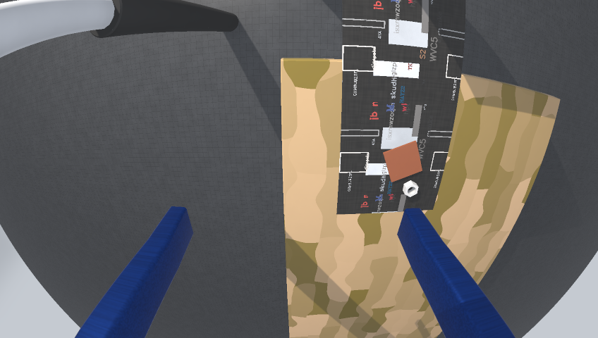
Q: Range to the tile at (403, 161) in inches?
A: 17.3 inches
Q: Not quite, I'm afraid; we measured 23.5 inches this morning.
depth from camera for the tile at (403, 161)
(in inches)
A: 23.5 inches
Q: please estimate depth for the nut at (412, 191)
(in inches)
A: 25 inches
